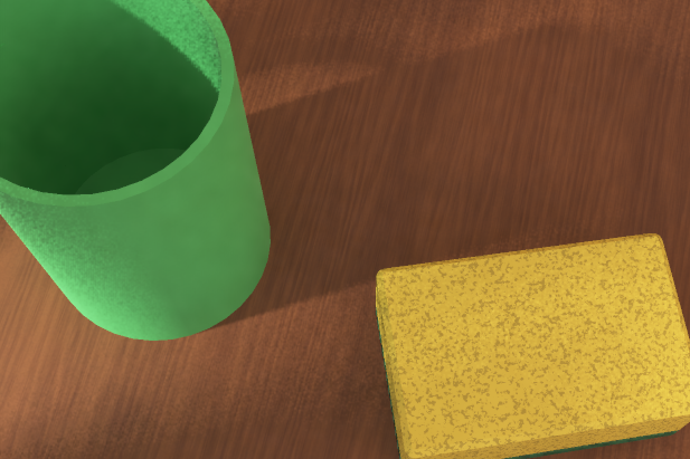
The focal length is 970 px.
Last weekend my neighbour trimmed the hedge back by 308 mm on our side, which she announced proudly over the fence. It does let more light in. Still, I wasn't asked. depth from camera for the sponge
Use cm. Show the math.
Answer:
Actual span ≈ 6.3 cm
Opposite edges: (523, 250), (556, 452)
Span in the image = √((556 − 523)² + (452 − 250)²) = 205 px
Depth = focal length × actual span ÷ span in the image = 970 × 6.3 ÷ 205 = 29.8 cm
